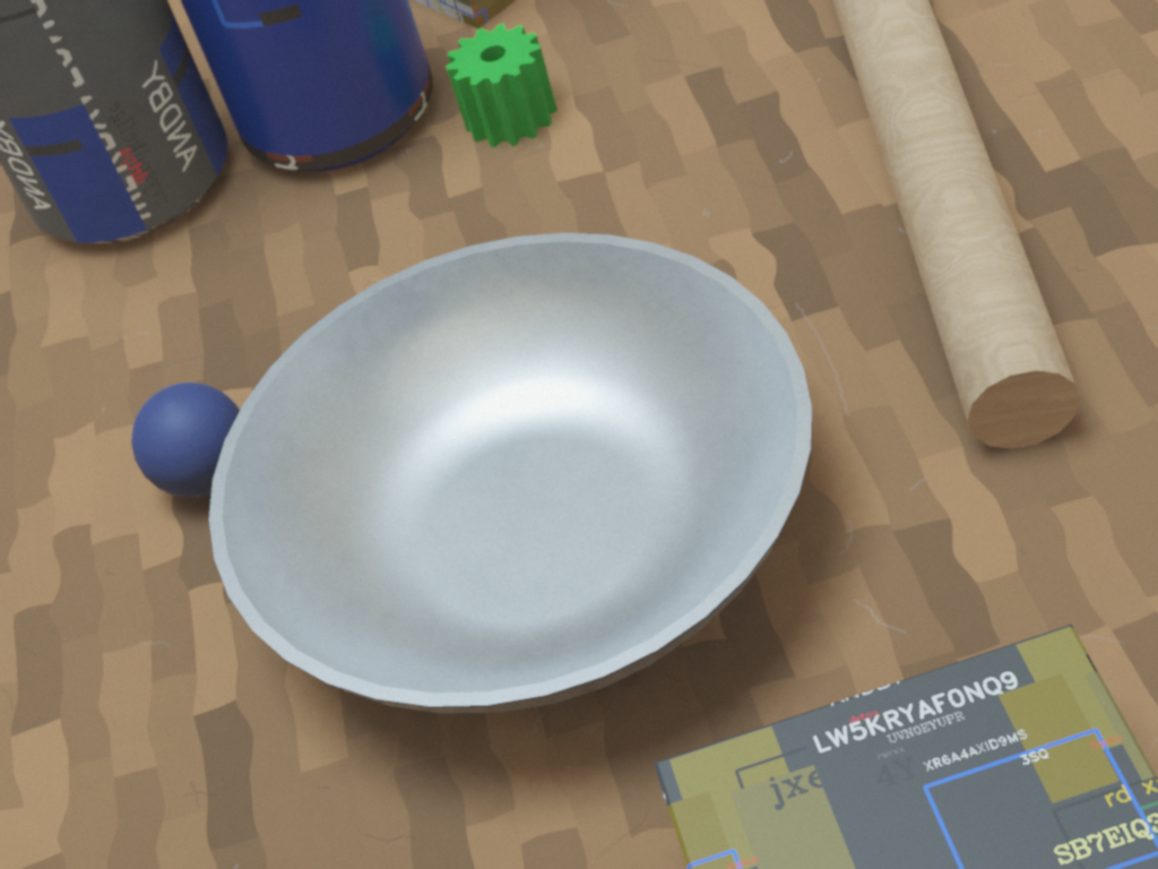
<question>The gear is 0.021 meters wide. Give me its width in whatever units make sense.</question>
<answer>0.021 meters</answer>
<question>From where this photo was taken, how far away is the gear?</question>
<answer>about 0.394 meters</answer>
